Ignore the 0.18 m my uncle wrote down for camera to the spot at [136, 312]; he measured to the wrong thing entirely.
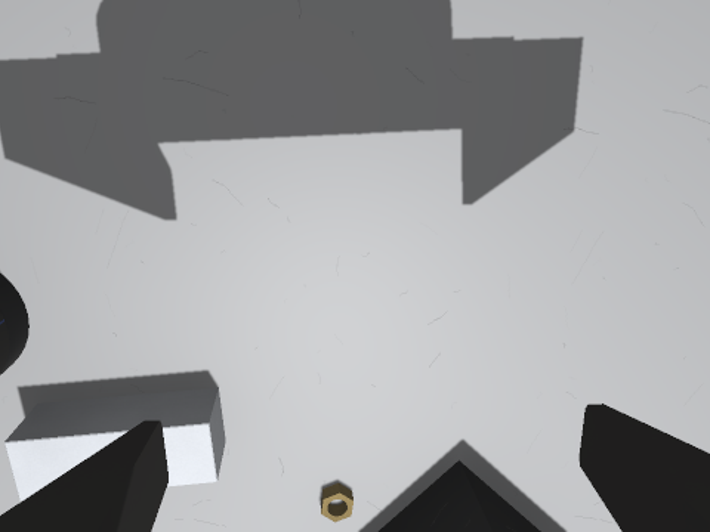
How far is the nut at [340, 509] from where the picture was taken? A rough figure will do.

0.23 m

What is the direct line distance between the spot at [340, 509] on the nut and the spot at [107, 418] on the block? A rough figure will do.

0.1 m

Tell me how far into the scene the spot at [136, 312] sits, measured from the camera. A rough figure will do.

0.2 m

